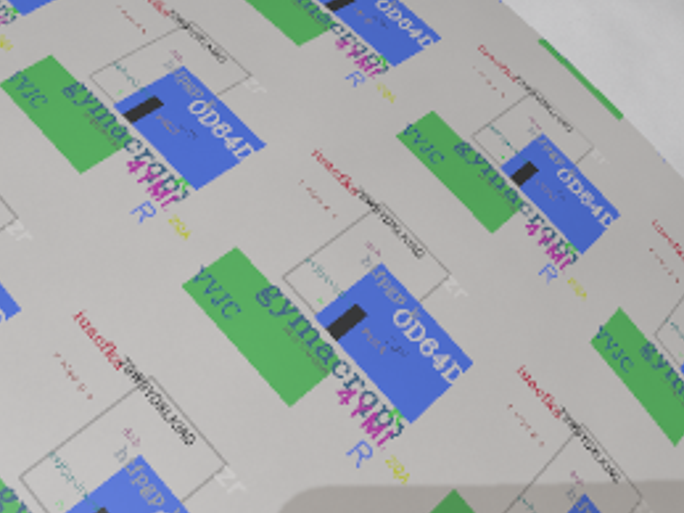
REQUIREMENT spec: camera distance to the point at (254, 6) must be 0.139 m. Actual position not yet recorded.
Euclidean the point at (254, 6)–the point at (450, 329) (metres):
0.085
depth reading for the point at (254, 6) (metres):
0.174
